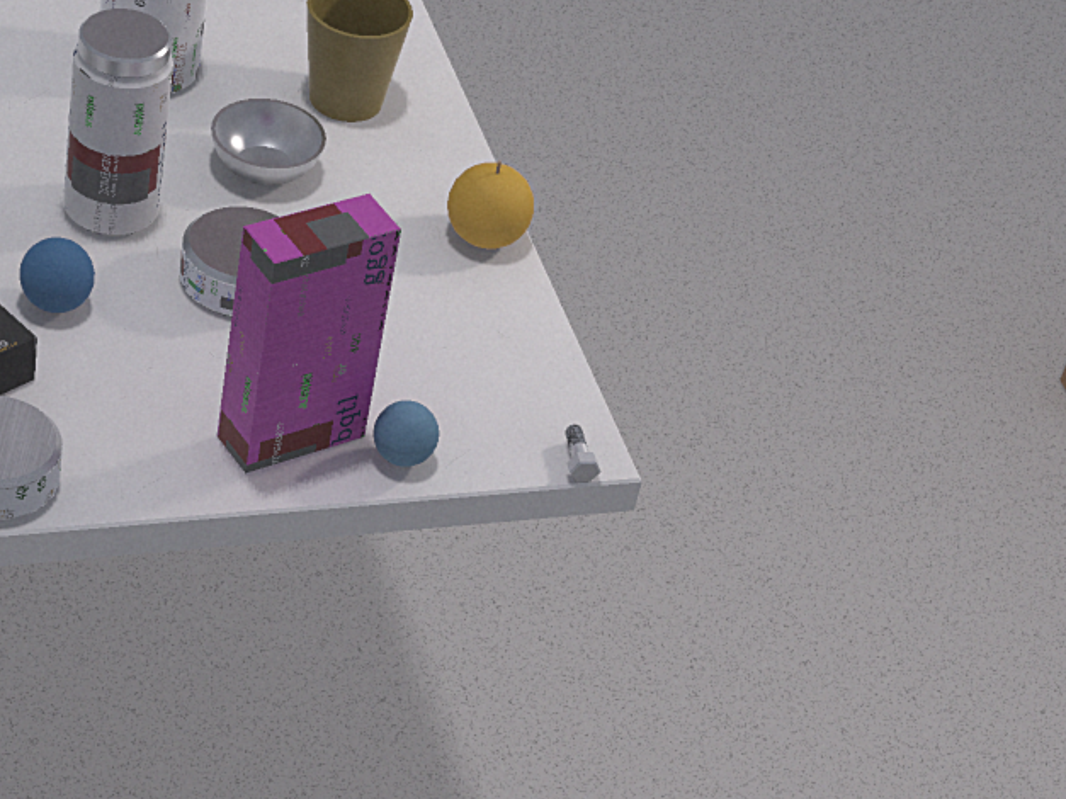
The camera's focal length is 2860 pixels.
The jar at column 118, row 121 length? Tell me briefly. My estimate is 0.16 meters.
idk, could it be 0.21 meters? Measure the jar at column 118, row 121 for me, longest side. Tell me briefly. Estimated 0.16 meters.
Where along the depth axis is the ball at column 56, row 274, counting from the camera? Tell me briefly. 1.88 meters.
